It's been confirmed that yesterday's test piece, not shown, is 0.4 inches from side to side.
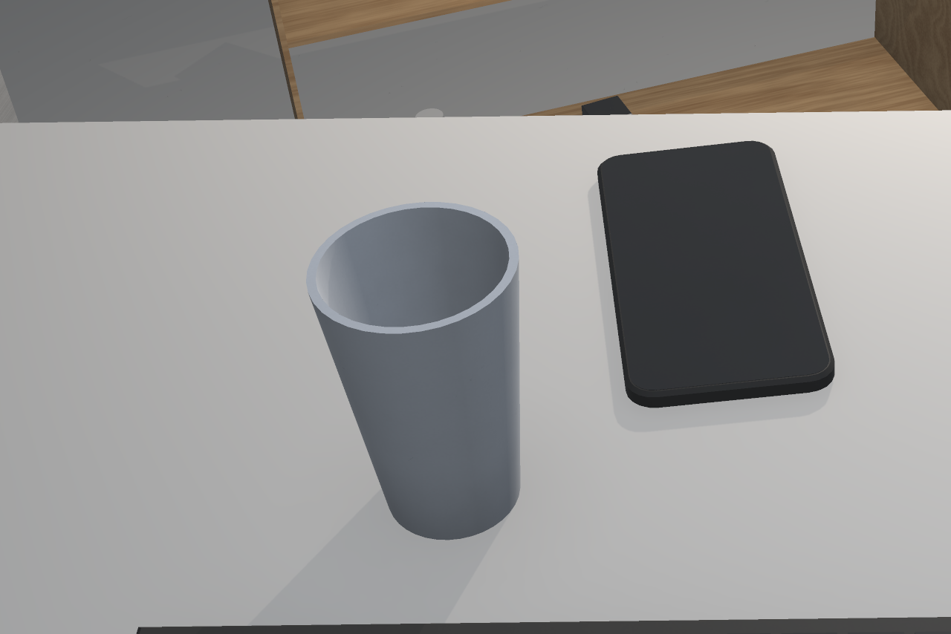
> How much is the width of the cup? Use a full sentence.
The physical width of the cup comes out to 2.2 inches.
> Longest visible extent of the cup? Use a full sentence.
Along its longest axis, the cup measures 4.4 inches.
